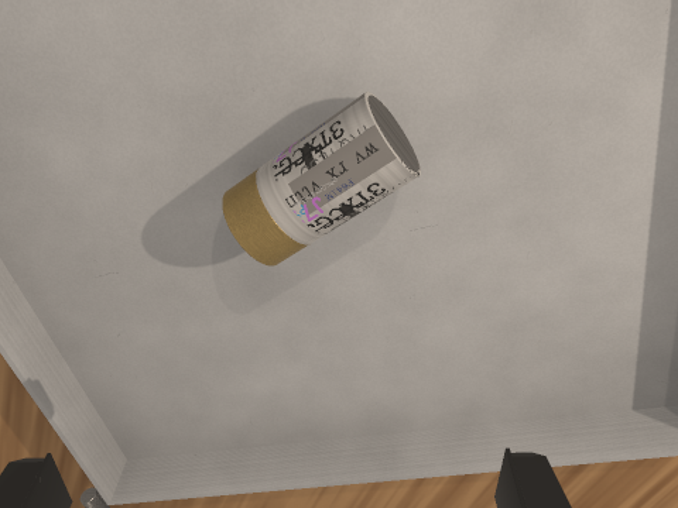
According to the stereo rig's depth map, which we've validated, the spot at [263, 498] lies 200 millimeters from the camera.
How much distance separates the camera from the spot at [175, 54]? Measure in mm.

116

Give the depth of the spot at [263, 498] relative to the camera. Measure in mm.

200

